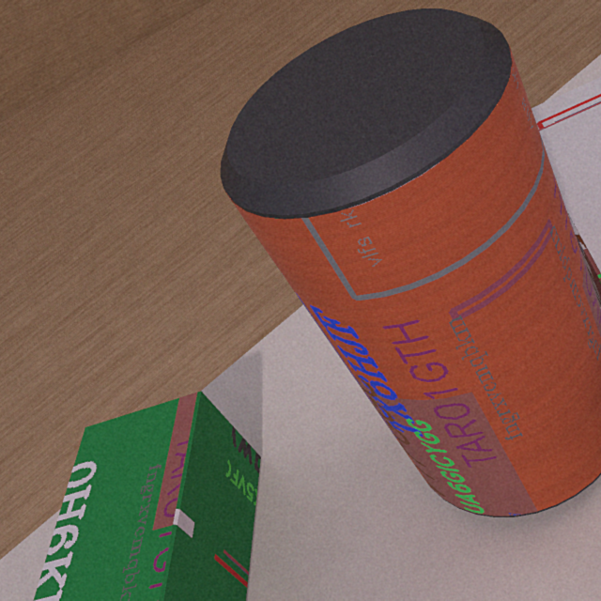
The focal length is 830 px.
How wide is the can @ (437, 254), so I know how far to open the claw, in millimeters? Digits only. 62
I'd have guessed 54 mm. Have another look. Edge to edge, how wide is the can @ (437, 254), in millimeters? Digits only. 62
